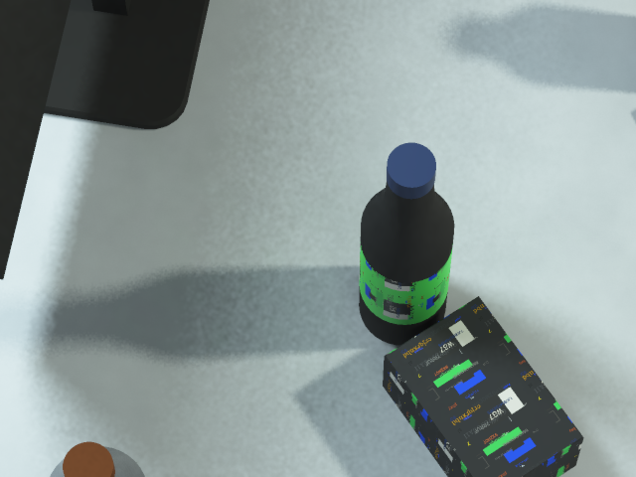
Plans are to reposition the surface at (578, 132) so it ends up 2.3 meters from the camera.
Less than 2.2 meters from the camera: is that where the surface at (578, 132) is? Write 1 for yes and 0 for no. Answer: 1
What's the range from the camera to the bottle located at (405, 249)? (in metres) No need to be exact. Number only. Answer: 1.6
